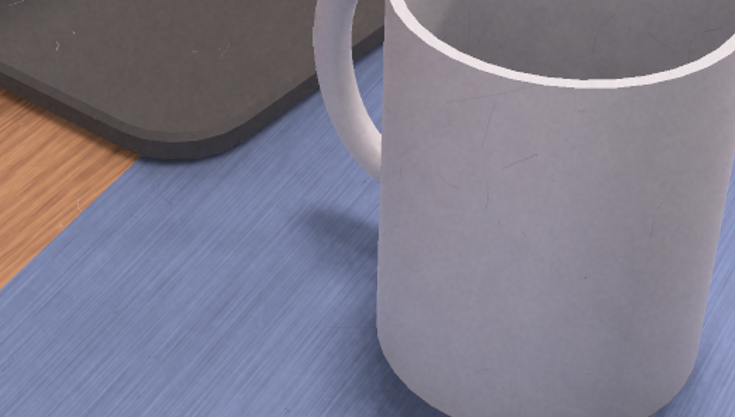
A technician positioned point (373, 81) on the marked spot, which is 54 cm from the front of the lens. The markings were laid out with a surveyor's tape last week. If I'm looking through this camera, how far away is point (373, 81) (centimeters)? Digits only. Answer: 54
